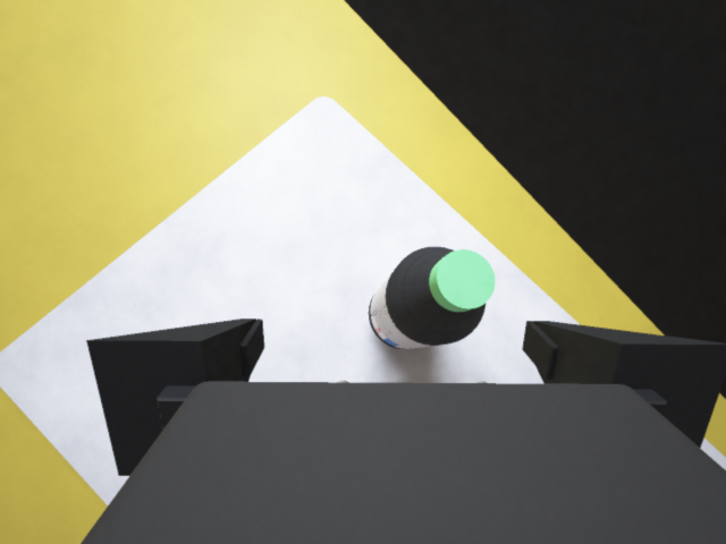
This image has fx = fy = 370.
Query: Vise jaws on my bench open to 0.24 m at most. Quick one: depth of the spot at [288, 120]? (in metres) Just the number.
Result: 0.356
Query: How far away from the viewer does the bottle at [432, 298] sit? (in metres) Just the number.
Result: 0.198
